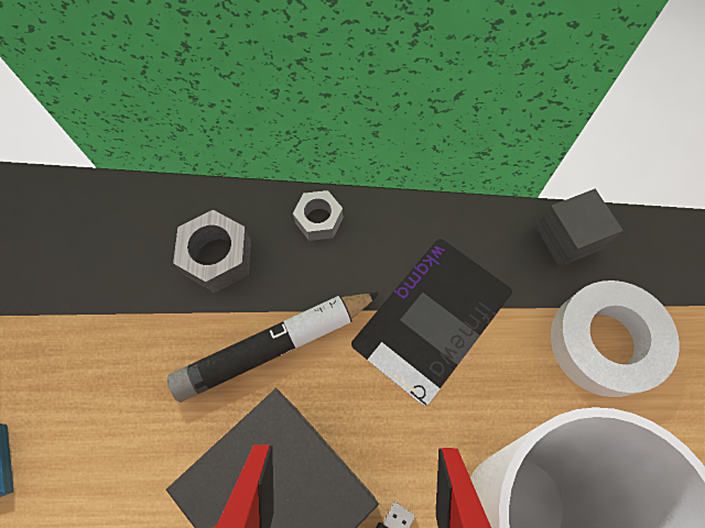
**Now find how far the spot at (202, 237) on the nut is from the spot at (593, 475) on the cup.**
Approximately 23.6 centimeters.

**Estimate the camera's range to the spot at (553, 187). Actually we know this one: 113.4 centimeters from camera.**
It's 113.4 centimeters, as stated.

